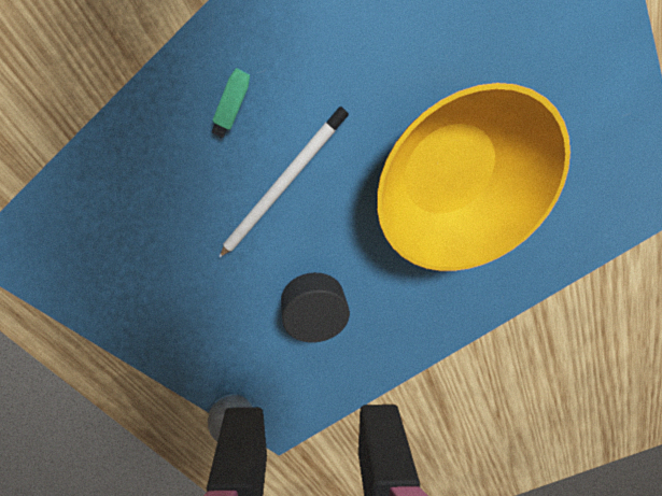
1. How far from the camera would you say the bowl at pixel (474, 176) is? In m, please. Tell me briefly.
Roughly 0.278 metres.
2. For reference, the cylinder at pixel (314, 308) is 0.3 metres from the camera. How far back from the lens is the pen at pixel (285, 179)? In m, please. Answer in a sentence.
The camera is 0.262 metres from the pen at pixel (285, 179).
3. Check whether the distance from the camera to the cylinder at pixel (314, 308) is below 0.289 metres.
no
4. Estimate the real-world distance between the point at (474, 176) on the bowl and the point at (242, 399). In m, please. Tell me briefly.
Straight line: 0.283 metres.
